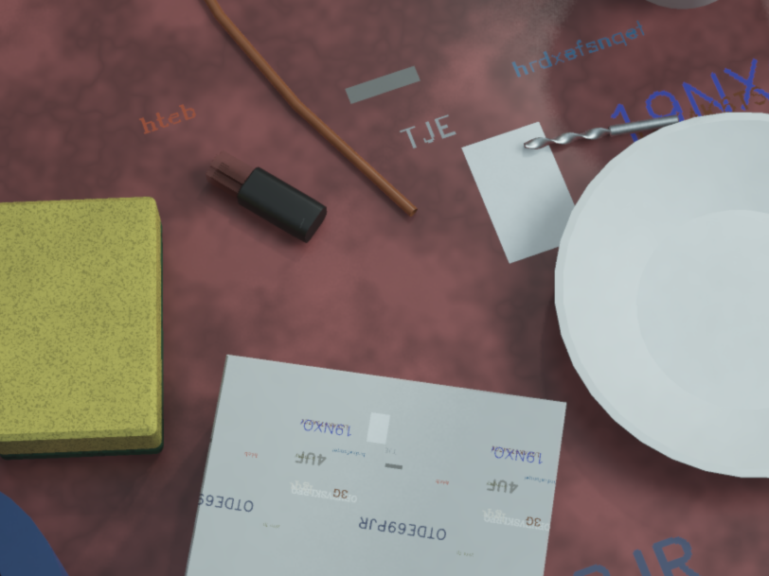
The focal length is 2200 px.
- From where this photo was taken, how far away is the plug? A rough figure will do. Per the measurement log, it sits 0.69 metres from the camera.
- 0.69 metres.
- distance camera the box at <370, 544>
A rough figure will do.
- Around 0.62 metres.
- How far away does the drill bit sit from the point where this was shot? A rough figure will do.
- Around 0.7 metres.
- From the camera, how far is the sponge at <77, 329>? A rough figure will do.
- Around 0.66 metres.
